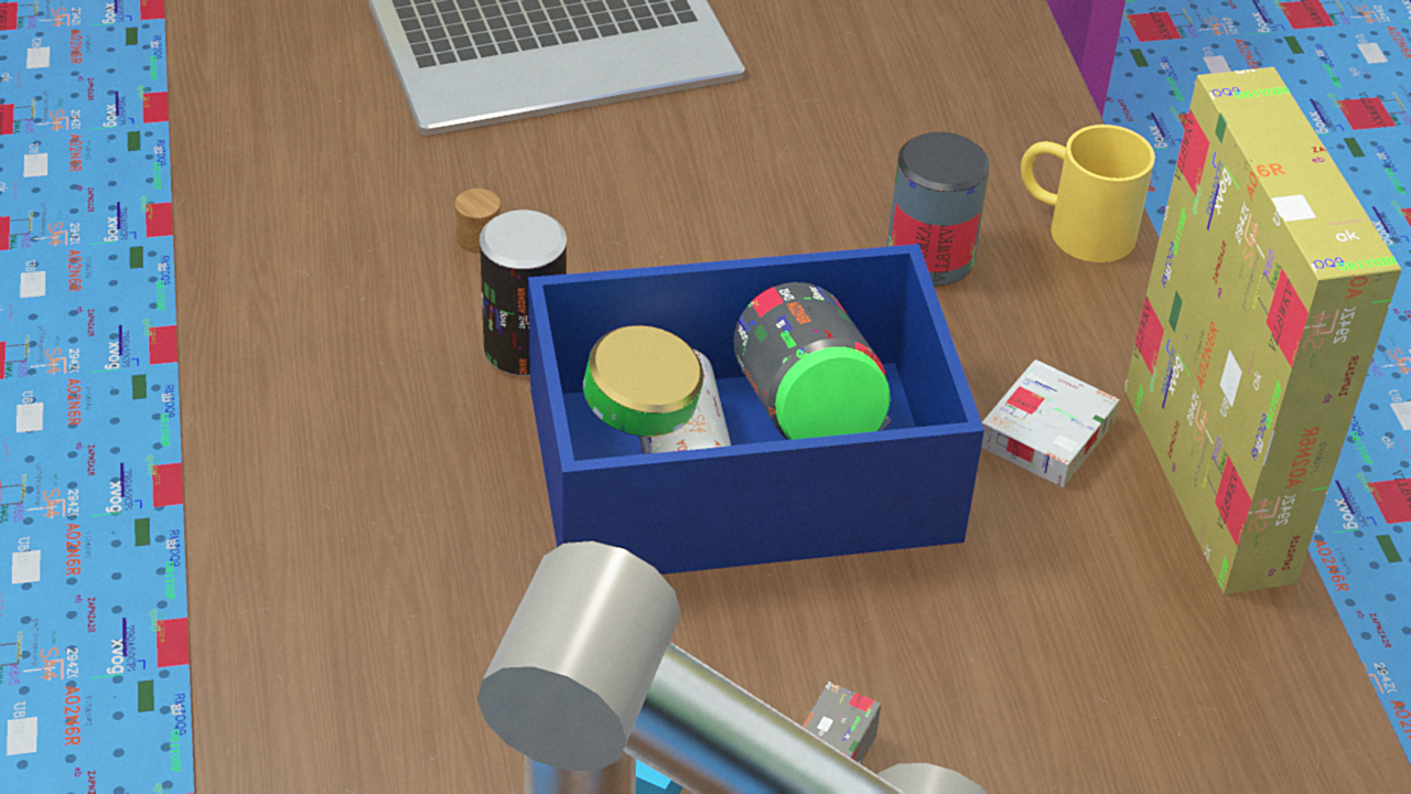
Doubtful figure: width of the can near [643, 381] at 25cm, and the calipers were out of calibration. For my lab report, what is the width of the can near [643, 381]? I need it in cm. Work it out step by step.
Depth ≈ 169.9 cm
Endpoints: (588, 367), (699, 395)
Span in the image = √((699 - 588)² + (395 - 367)²) = 114 px
Focal length ≈ 2350 px
Real span = depth · span in the image / focal length = 169.9 · 114 / 2350 = 8.2 cm
